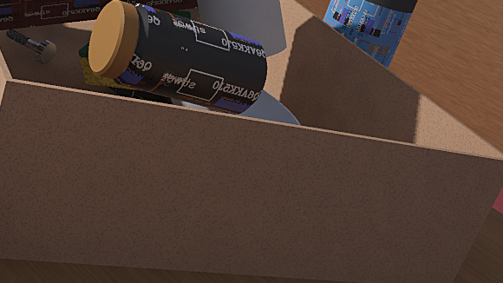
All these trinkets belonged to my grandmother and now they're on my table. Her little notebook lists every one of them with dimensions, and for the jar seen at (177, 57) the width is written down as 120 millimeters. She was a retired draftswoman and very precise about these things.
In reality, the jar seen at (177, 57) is 120 millimeters wide.
